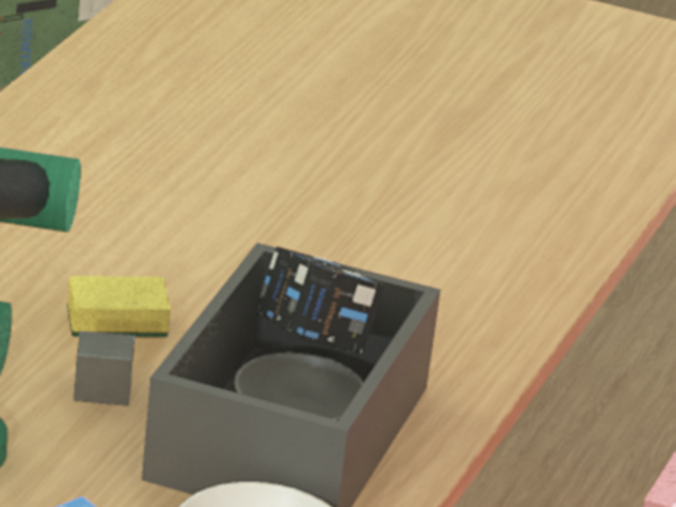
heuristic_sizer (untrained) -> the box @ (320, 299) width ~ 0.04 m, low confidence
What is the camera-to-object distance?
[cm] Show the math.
Physical size ≈ 8.0 cm
Opposite edges: (307, 339), (332, 262)
Size in the image = √((332 − 307)² + (339 − 262)²) = 81 px
Focal length ≈ 3010 px
Distance from the camera = focal length × physical size ÷ size in the image = 3010 × 8.0 ÷ 81 = 297.3 cm
